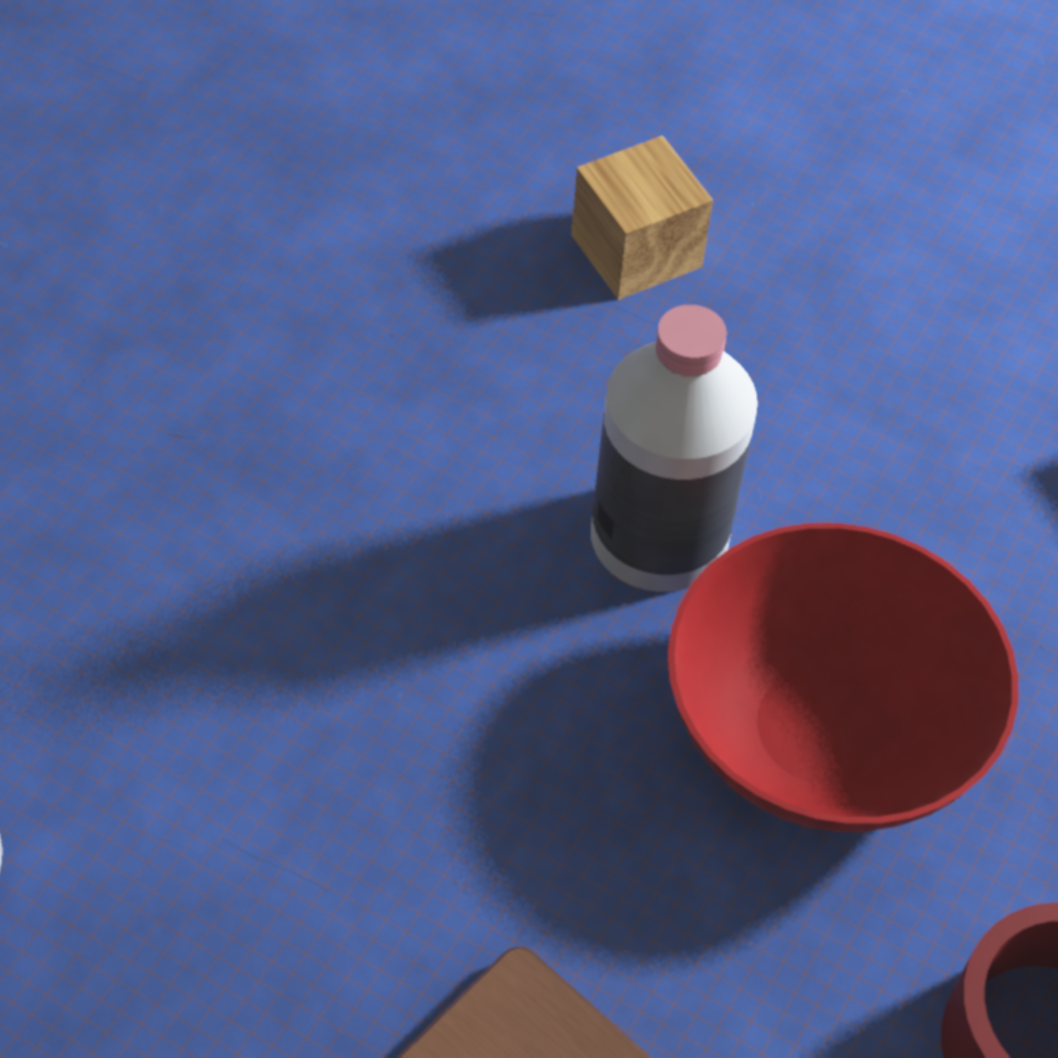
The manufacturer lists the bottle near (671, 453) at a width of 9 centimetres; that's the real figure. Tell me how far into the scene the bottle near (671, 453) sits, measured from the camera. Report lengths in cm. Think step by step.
True size = 9.0 cm (your figure)
Edges: (601, 434), (746, 461)
Apparent size = sqrt((746 - 601)^2 + (461 - 434)^2) = 147 px
Focal length: about 2160 px
Distance from the camera = focal length * true size / apparent size = 2160 * 9.0 / 147 = 132.2 cm
